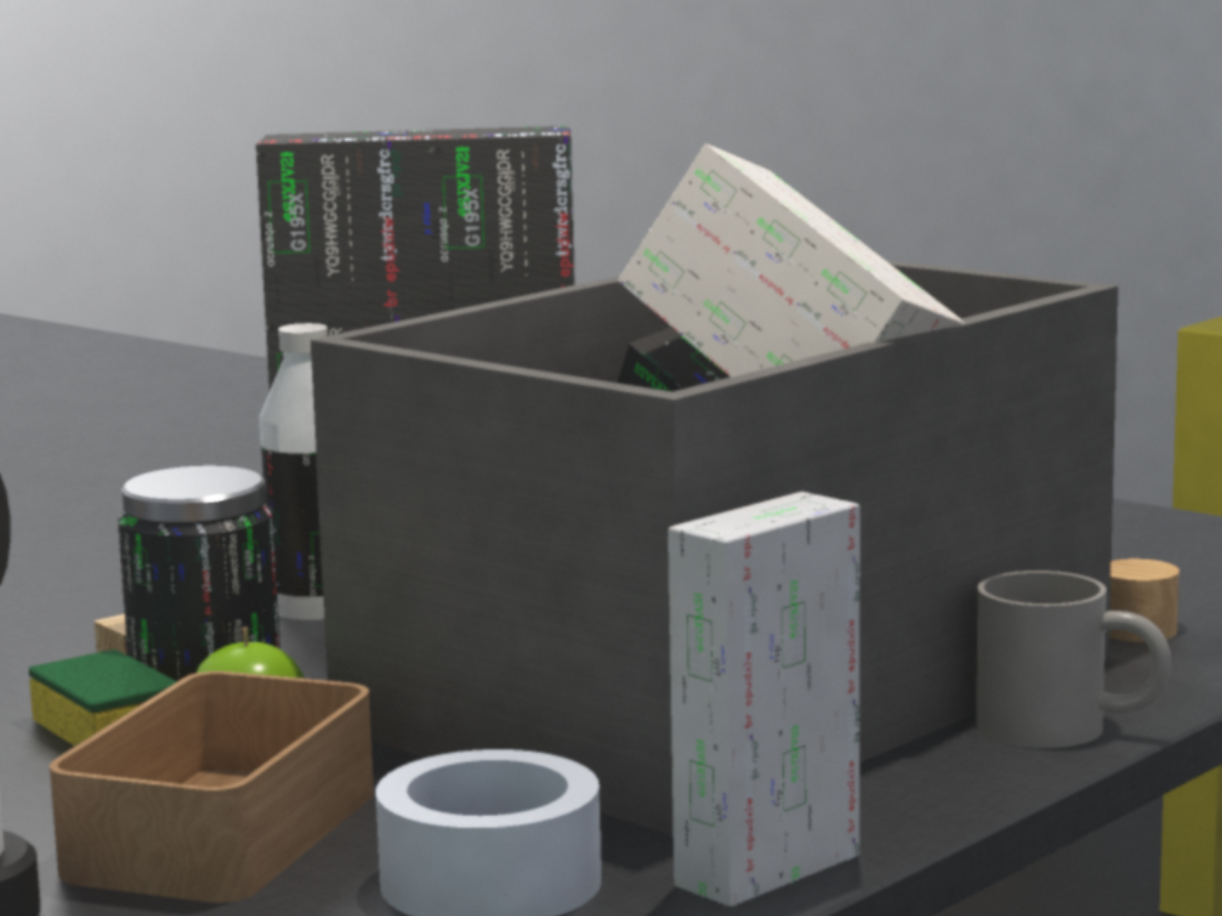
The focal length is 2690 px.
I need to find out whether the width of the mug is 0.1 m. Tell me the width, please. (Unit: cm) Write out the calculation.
Distance: about 142.9 cm
Edges: (978, 658), (1171, 661)
Size in pixels = sqrt((1171 - 978)^2 + (661 - 658)^2) = 193 px
Real size = distance * size in pixels / focal length = 142.9 * 193 / 2690 = 10.3 cm
